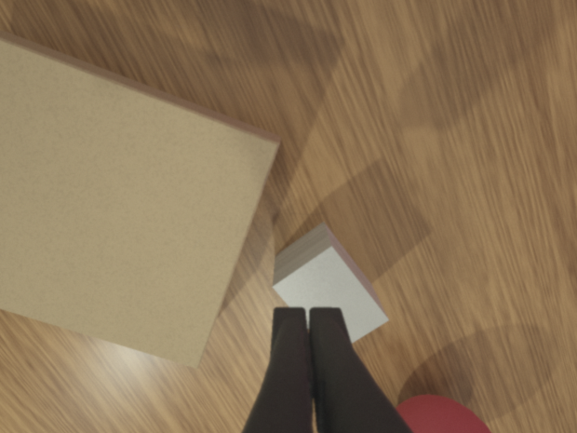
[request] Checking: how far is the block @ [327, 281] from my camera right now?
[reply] 14 centimetres
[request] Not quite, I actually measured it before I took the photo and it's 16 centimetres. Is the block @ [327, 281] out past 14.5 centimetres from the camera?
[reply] yes
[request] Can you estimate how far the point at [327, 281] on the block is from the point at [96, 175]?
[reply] 10.9 centimetres
